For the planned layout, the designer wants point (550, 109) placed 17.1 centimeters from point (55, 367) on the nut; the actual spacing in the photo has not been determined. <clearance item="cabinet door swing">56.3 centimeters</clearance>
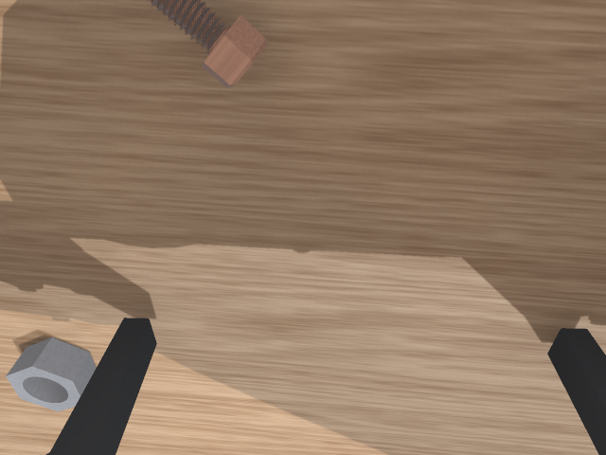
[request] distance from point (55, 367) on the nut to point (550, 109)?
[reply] approx. 13.5 centimeters
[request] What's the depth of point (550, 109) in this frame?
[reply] approx. 7.8 centimeters
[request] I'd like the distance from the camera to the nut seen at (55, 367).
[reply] approx. 12.1 centimeters
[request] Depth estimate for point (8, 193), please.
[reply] approx. 9.7 centimeters
